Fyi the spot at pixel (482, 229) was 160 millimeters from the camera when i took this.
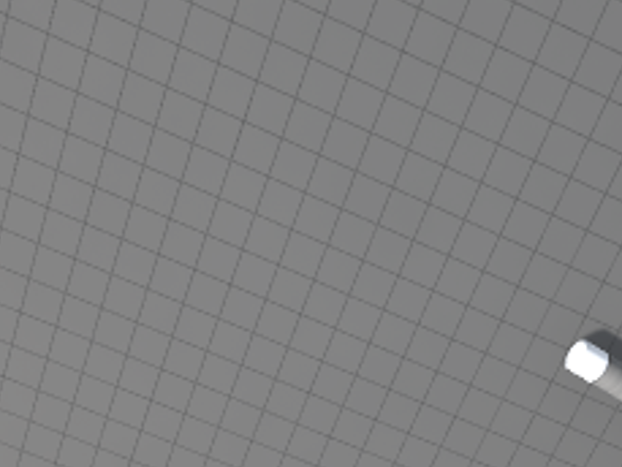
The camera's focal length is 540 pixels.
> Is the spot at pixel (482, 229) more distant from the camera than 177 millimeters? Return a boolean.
false
